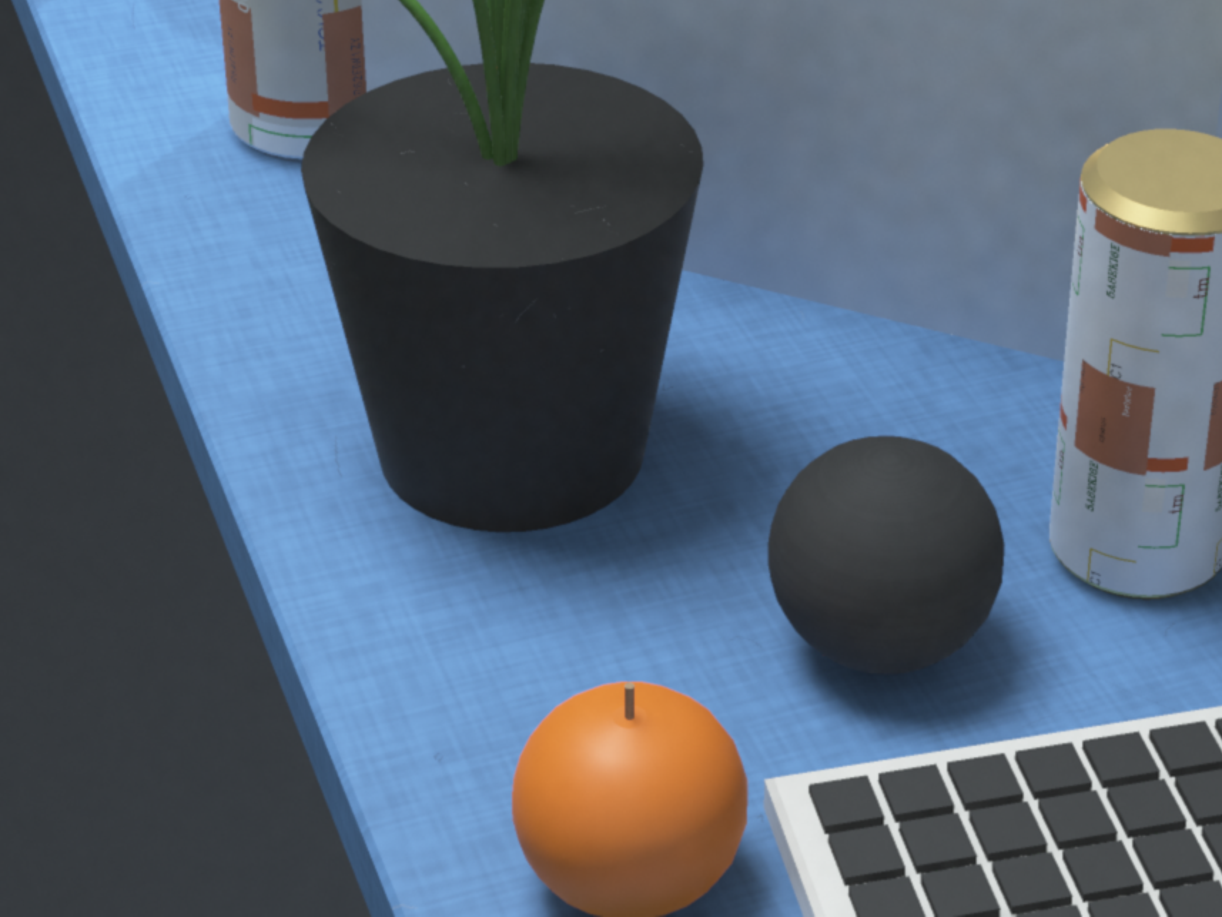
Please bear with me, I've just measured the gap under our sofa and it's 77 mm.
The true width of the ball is 65 mm.
